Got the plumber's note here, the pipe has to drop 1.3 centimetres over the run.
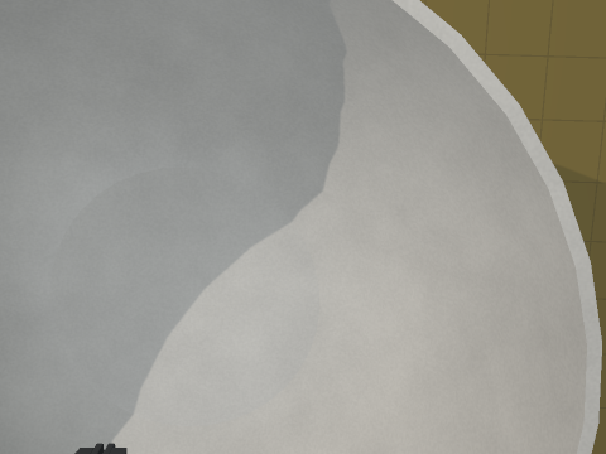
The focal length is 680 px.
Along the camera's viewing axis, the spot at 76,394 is 21 centimetres out.
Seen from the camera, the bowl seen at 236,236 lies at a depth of 20 centimetres.
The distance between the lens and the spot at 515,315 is 16 centimetres.
